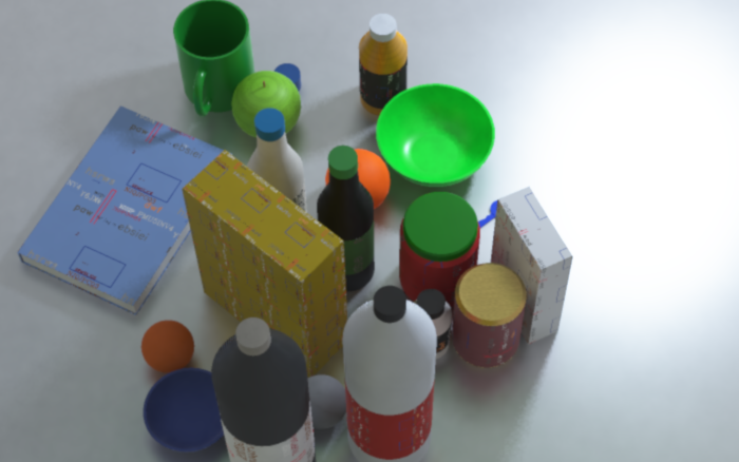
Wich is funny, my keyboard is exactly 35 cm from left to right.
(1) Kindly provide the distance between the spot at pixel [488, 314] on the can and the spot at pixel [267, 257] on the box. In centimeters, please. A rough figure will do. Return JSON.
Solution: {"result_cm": 25}
